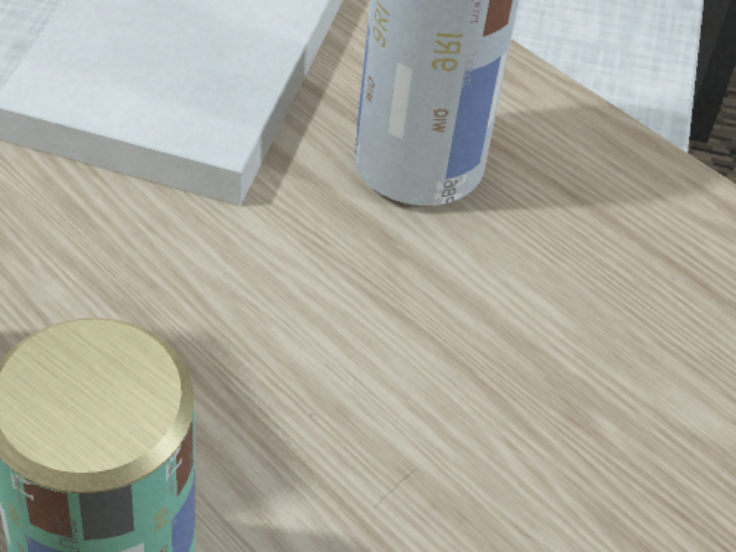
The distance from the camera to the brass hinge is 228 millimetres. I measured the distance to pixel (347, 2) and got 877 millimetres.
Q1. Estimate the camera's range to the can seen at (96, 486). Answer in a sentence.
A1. The distance from the camera to the can seen at (96, 486) is 475 millimetres.

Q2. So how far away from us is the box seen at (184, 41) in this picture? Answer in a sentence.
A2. The box seen at (184, 41) has a depth from the camera of 798 millimetres.

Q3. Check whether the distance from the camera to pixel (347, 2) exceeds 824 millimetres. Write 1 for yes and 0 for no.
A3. 1

